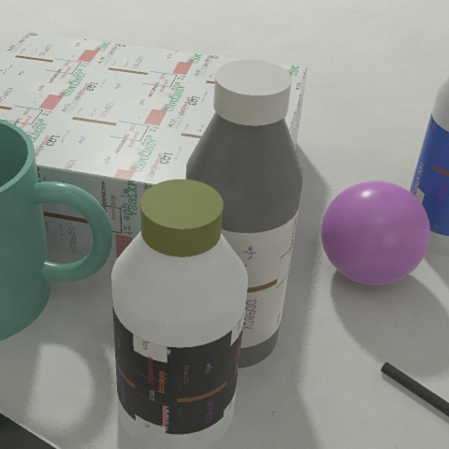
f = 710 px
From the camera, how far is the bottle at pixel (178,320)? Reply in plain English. The bottle at pixel (178,320) is at a depth of 26 centimeters.
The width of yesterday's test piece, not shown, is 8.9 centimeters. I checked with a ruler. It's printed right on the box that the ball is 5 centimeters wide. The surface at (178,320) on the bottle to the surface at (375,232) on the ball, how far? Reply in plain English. Taking depth into account, the surface at (178,320) on the bottle and the surface at (375,232) on the ball are 13 centimeters apart.
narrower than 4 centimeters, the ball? No.
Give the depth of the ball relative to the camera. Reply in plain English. The camera depth at the ball is 33 centimeters.
